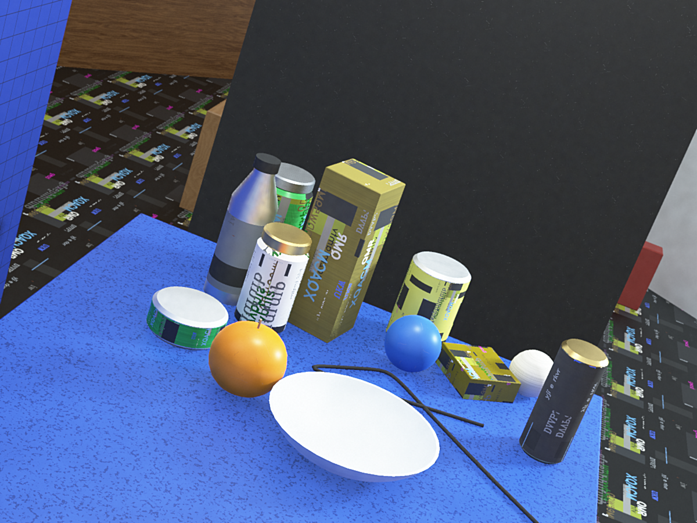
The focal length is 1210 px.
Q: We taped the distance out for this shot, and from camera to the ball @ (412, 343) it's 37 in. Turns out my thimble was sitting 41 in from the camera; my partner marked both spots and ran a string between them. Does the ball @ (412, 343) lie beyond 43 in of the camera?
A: no
